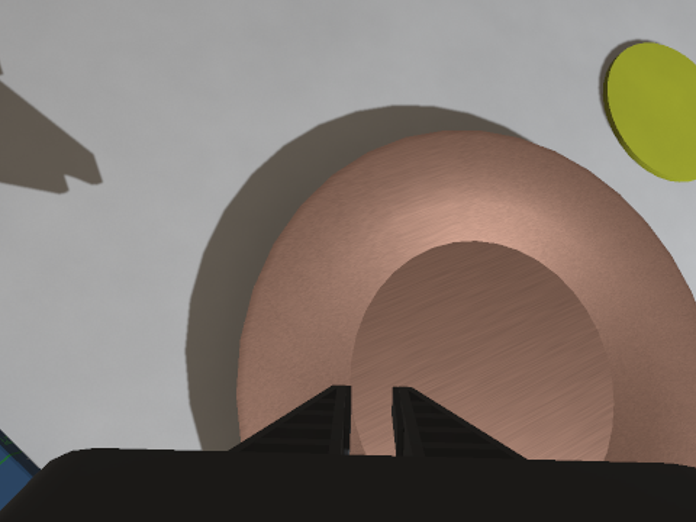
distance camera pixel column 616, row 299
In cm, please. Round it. The z-distance from the camera to pixel column 616, row 299 is 32 centimetres.
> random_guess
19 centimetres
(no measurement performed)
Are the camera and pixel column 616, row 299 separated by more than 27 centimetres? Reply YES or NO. YES
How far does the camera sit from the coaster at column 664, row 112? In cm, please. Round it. The z-distance from the camera to the coaster at column 664, row 112 is 37 centimetres.
